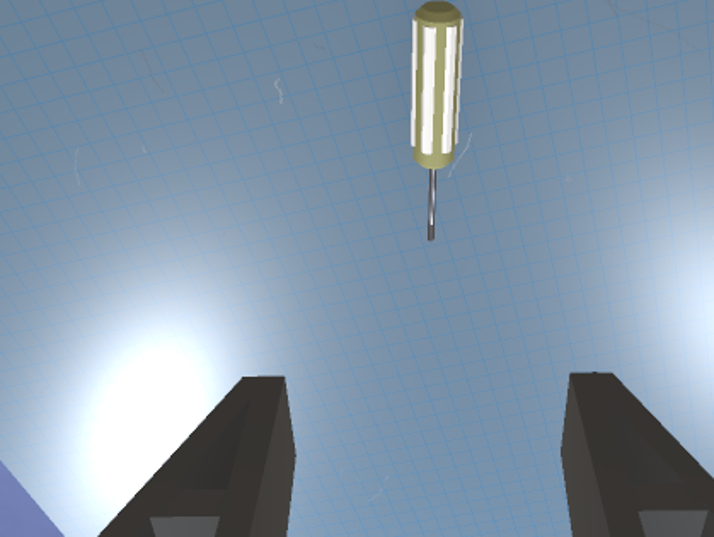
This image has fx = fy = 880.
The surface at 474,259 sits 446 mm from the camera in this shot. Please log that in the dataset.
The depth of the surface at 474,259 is 446 mm.
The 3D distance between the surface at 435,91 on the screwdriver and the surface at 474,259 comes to 109 mm.
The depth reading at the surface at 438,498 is 569 mm.
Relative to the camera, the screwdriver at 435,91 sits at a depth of 366 mm.
